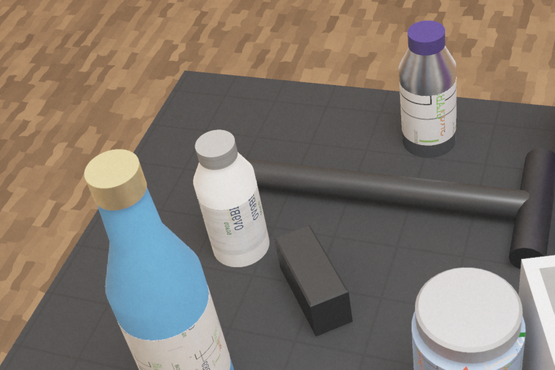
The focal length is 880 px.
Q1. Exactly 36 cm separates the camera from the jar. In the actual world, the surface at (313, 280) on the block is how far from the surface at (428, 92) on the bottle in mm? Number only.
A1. 139

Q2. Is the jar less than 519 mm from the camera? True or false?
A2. True

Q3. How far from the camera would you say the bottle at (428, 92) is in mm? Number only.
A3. 520

